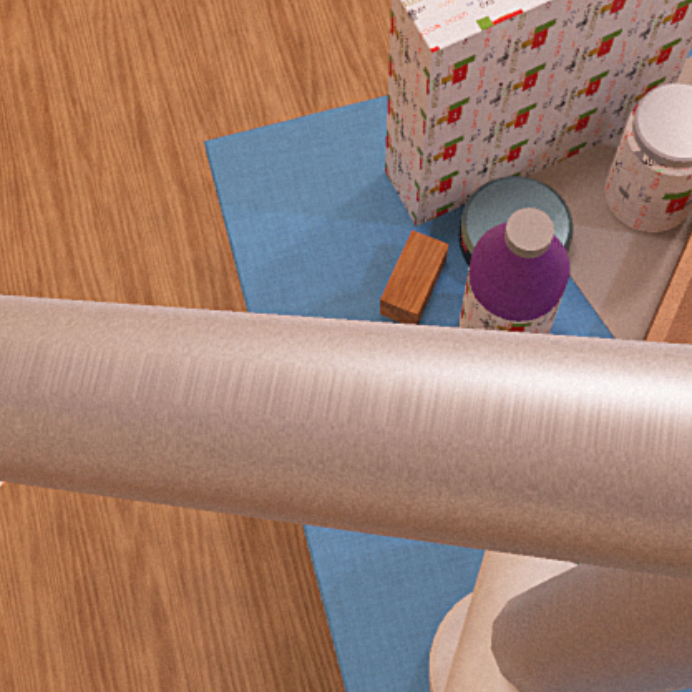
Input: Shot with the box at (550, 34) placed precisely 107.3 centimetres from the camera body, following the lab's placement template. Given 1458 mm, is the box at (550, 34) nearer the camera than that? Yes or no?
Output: yes
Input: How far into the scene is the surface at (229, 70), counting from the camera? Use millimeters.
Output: about 2182 mm
